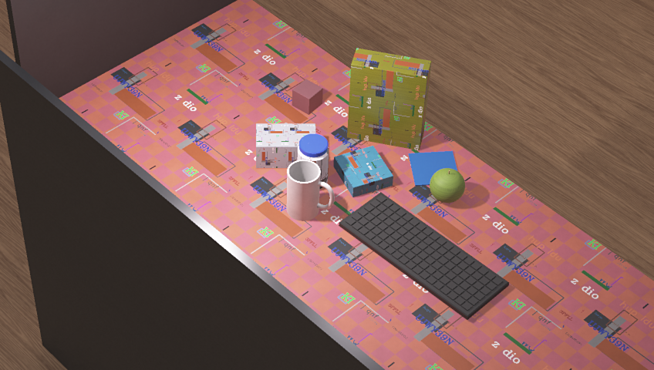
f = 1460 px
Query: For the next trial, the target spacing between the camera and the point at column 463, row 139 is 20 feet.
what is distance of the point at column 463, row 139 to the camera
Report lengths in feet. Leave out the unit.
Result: 14.6
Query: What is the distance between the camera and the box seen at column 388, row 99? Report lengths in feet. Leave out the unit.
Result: 10.4
